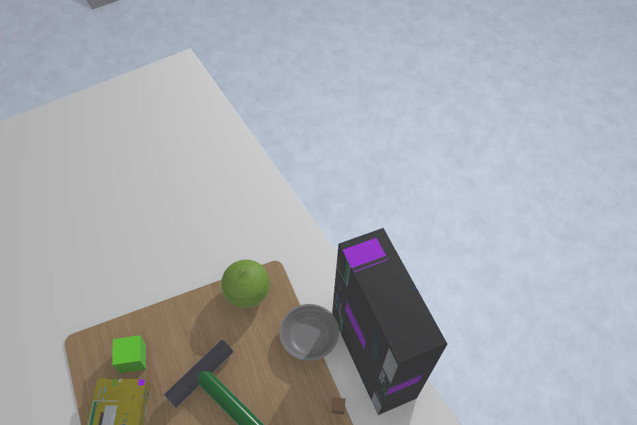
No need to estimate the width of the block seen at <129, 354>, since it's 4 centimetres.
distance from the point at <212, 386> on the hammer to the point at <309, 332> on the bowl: 15 centimetres
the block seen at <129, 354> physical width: 4 centimetres
